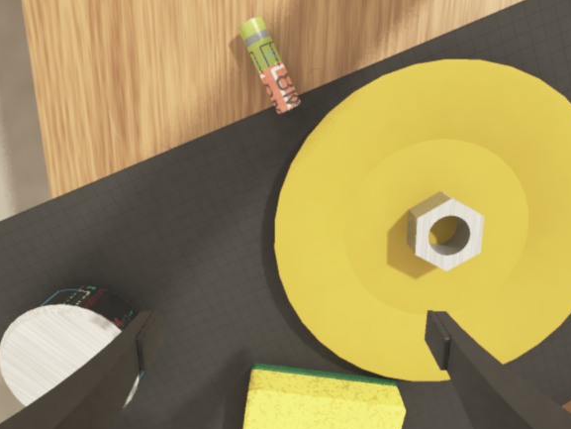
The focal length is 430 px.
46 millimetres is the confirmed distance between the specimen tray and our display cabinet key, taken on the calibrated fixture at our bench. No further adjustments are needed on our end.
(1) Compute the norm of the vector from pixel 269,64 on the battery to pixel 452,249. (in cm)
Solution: About 15.1 centimeters
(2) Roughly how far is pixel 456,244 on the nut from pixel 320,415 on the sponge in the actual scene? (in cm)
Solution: About 13.9 centimeters
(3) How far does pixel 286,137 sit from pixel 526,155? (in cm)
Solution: About 14.3 centimeters
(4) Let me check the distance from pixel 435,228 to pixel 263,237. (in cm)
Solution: About 10.9 centimeters
